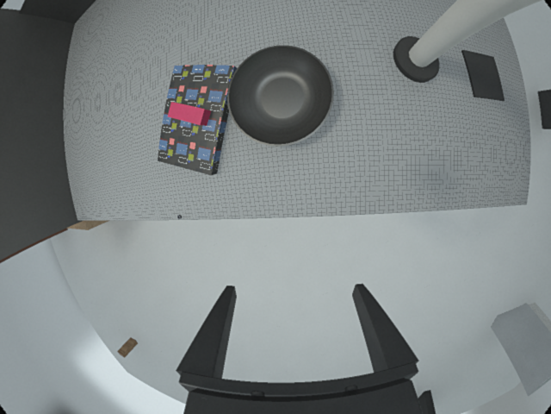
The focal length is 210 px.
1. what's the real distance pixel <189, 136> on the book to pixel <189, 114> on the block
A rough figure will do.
Around 5 centimetres, point to point.
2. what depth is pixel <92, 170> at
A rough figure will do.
The camera is 51 centimetres from pixel <92, 170>.
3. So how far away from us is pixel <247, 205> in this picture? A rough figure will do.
That's 41 centimetres.
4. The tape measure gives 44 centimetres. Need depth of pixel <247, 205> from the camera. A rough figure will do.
It's 44 centimetres, as stated.
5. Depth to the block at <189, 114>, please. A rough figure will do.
Depth: 36 centimetres.
